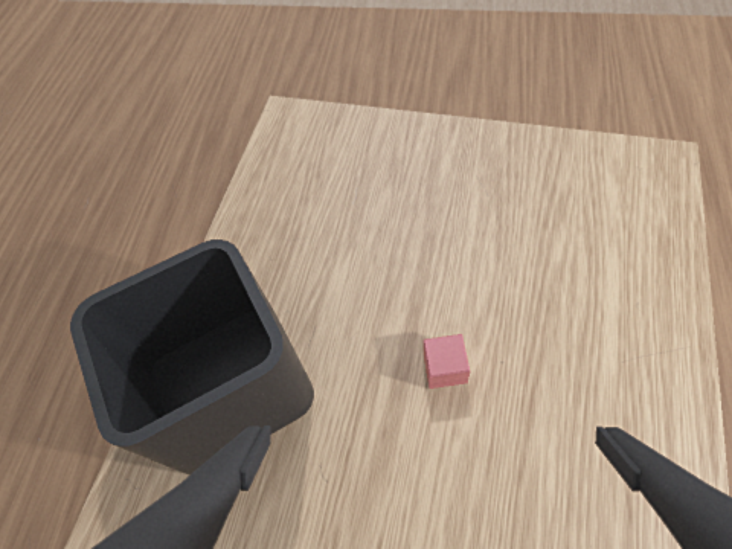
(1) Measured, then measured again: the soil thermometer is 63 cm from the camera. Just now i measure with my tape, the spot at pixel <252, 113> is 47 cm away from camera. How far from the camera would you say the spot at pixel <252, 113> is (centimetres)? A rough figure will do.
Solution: 47
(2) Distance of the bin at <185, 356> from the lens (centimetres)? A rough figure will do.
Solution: 36
